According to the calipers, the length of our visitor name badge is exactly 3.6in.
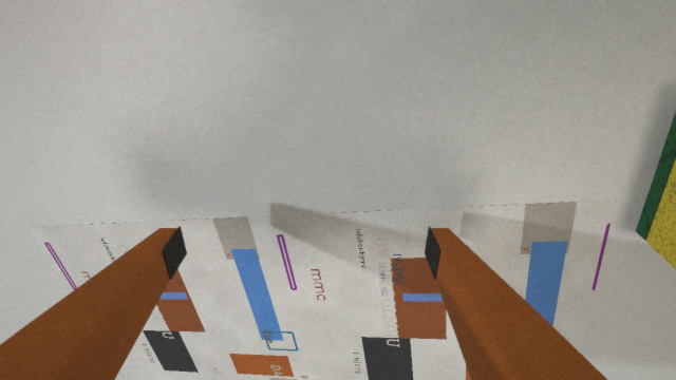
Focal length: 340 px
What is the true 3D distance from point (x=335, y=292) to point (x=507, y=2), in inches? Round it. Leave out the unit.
6

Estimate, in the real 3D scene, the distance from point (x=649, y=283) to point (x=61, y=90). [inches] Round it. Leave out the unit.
11

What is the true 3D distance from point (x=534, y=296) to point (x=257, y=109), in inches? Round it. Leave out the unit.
6

